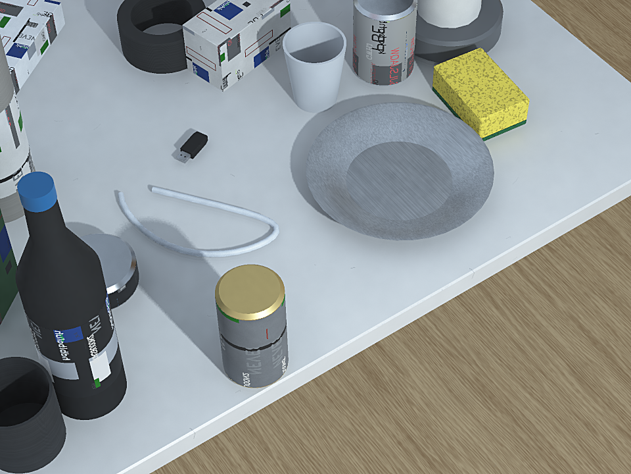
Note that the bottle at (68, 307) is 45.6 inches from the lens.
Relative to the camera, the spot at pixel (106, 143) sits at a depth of 60.5 inches.
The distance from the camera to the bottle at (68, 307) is 45.6 inches.
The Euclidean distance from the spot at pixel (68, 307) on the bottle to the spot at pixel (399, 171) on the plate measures 18.9 inches.
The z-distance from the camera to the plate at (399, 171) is 58.9 inches.
